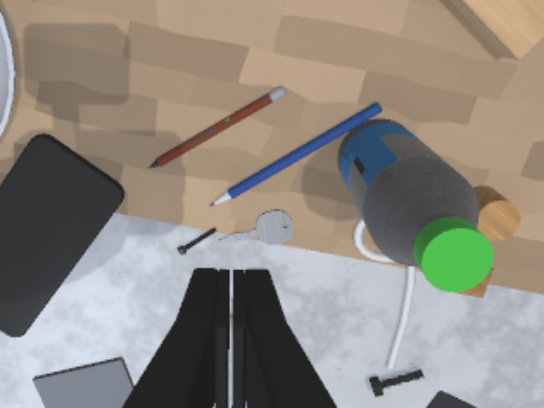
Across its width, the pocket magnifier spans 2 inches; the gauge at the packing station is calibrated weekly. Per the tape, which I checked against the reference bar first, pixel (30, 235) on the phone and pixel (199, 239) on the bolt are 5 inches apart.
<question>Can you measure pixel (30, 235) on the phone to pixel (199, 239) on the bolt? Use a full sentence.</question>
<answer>The Euclidean distance from pixel (30, 235) on the phone to pixel (199, 239) on the bolt measures 5 inches.</answer>
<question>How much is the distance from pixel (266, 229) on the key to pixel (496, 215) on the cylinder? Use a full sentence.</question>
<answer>From pixel (266, 229) on the key to pixel (496, 215) on the cylinder it is 6 inches.</answer>
